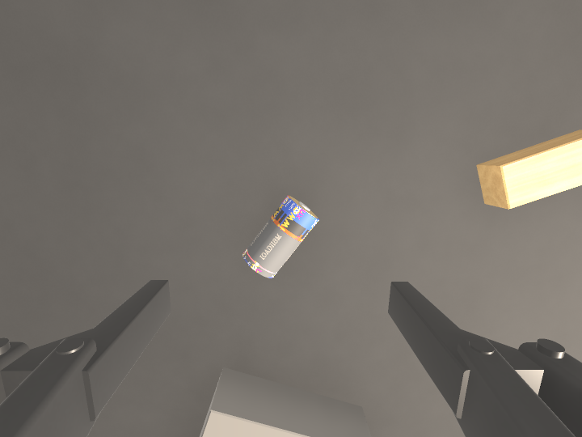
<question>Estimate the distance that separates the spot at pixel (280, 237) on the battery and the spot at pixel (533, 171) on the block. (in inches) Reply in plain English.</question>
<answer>Measured in 3D, the distance from the spot at pixel (280, 237) on the battery to the spot at pixel (533, 171) on the block is 6.2 inches.</answer>
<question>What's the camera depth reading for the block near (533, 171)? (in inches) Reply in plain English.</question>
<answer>In camera coordinates, the block near (533, 171) has a depth of 7 inches.</answer>
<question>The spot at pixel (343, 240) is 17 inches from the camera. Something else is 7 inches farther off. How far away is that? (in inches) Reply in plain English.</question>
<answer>That would be 24 inches.</answer>
